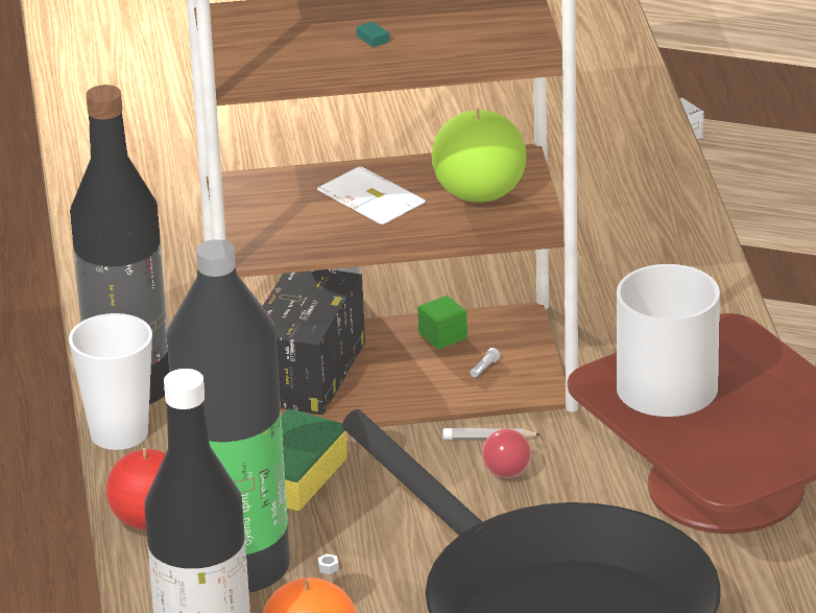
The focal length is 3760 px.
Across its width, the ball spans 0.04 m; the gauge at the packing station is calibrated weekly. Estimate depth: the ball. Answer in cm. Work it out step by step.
Real size ≈ 4.0 cm (your figure)
Edges: (482, 453), (530, 453)
Apparent size = 530 − 482 = 48 px
Depth = focal length × real size / apparent size = 3760 × 4.0 / 48 = 313.3 cm
